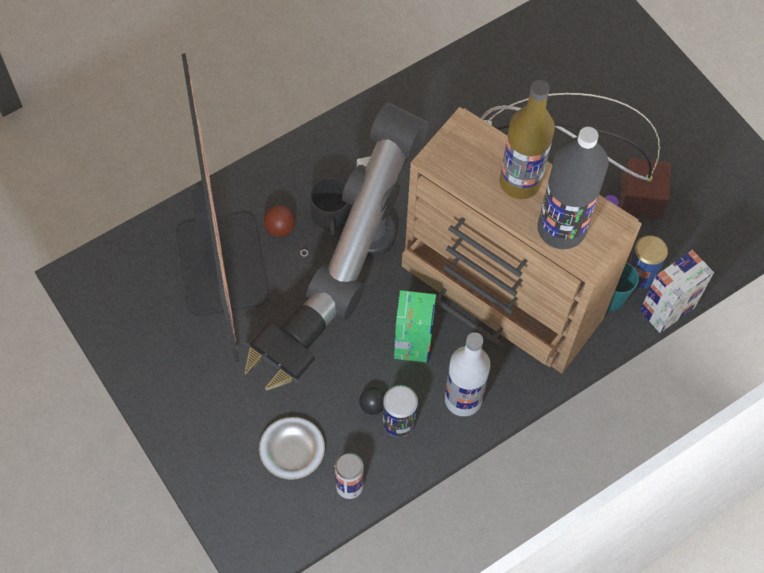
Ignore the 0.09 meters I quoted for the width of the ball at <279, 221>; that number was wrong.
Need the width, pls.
0.06 meters
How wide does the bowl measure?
0.13 meters
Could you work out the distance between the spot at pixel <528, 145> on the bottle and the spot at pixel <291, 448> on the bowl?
0.8 meters
